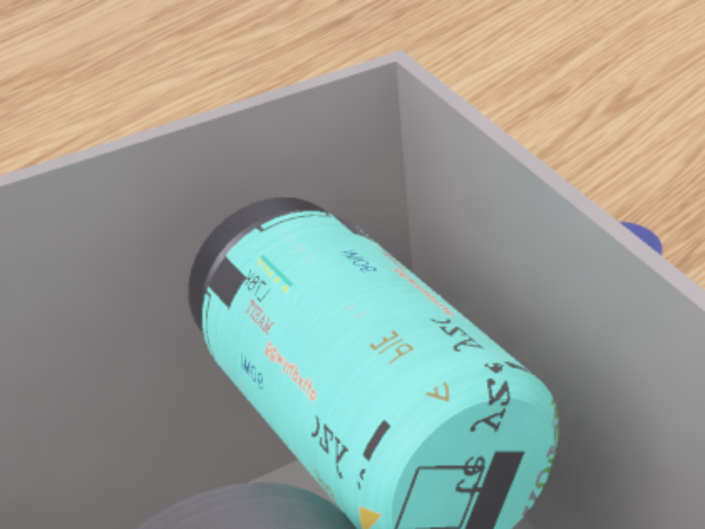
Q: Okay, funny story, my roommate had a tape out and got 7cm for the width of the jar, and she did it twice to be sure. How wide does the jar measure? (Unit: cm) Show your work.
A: Physical span: about 7.0 cm (from the question)
Answer: 7.0 cm
